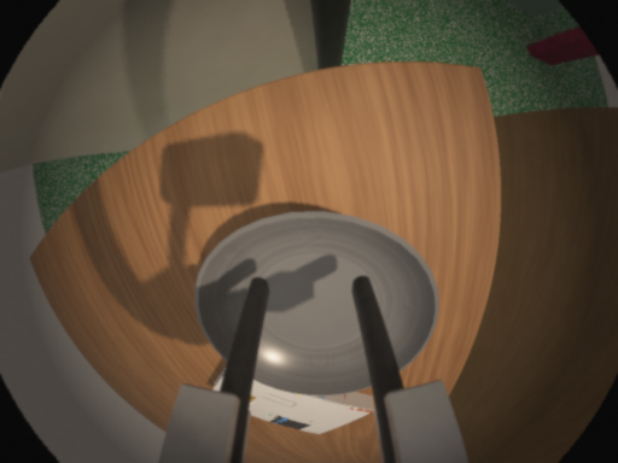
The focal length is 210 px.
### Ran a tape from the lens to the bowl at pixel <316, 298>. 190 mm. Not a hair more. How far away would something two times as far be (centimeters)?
Going by the figure you gave, it's 38cm.

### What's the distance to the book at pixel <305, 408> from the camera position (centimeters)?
The camera is 23.1cm from the book at pixel <305, 408>.

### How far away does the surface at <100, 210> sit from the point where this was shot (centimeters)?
Depth: 18.8cm.

